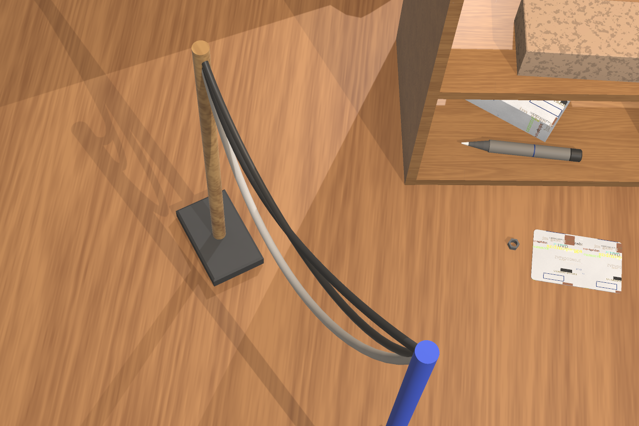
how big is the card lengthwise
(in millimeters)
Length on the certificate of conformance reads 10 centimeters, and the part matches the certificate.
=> 100 millimetres.
